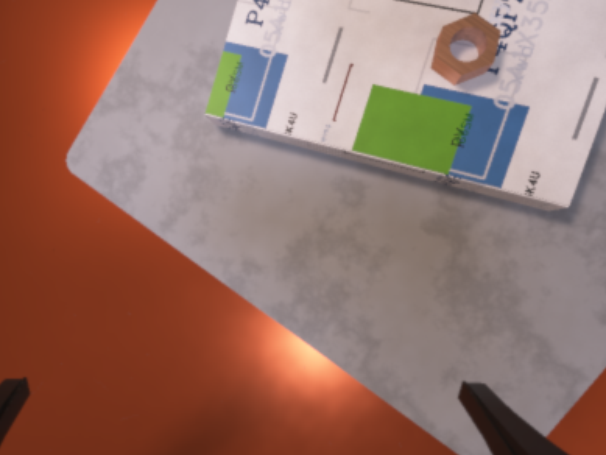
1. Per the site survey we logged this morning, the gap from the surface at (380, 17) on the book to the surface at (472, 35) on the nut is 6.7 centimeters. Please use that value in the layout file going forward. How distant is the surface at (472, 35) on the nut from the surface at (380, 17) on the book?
6.7 centimeters
